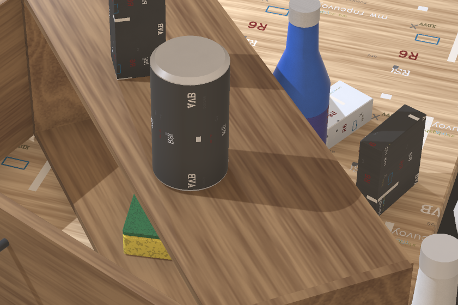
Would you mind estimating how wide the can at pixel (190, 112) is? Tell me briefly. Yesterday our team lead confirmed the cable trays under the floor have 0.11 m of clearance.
About 0.06 m across.
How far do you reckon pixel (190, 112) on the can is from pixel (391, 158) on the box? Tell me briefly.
The distance is about 0.35 m.
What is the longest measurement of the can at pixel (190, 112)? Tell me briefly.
Roughly 0.13 m.
